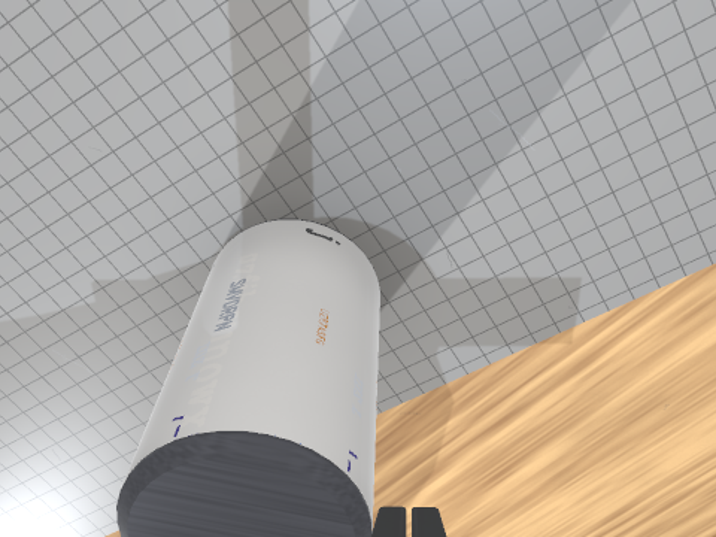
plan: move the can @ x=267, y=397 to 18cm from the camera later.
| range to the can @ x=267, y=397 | 20cm |
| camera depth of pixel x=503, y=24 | 25cm |
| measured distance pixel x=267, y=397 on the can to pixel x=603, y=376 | 18cm |
